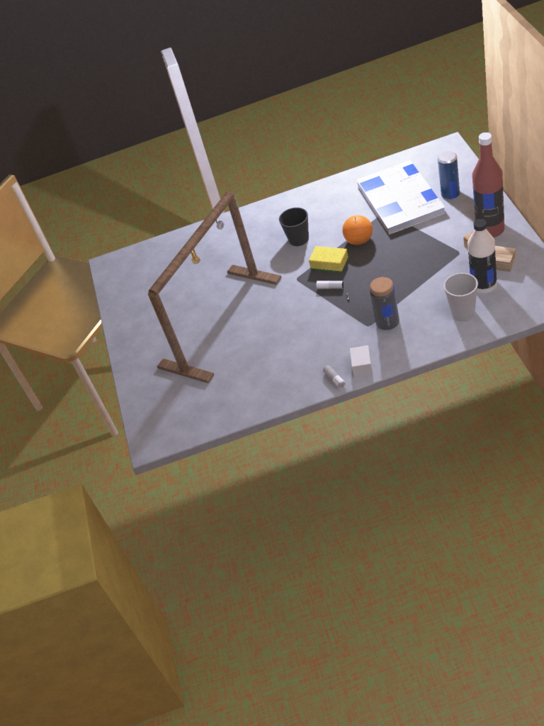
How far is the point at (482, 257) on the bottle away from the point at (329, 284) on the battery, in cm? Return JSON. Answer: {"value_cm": 42}
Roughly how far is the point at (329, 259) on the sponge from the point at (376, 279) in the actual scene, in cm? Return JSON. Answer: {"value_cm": 27}
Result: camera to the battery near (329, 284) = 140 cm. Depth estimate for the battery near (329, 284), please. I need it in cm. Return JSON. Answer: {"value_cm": 140}
